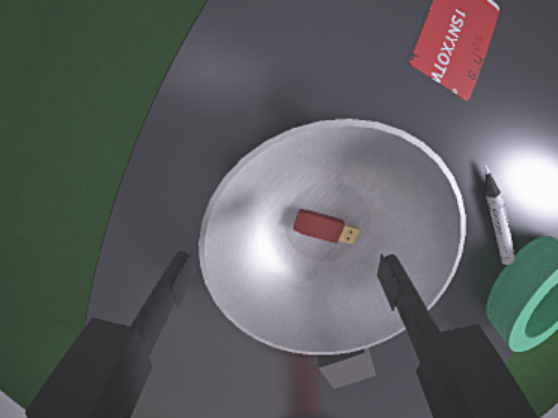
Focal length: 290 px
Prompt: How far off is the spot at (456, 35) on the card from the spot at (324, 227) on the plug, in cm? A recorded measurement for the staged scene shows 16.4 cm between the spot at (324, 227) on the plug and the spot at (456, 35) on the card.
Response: 16.4

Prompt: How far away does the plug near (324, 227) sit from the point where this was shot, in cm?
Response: 19.1

